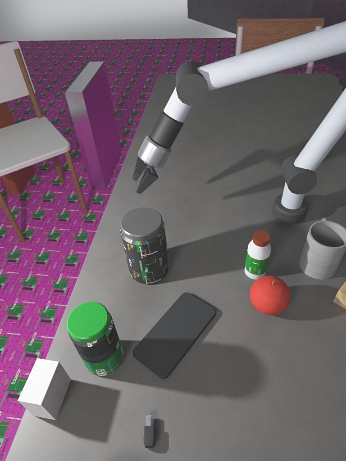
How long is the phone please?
15.7cm
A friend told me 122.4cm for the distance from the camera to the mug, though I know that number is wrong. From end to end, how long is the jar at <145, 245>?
15.5cm
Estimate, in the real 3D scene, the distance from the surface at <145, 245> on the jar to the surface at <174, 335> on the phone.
16.7cm
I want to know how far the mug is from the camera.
64cm
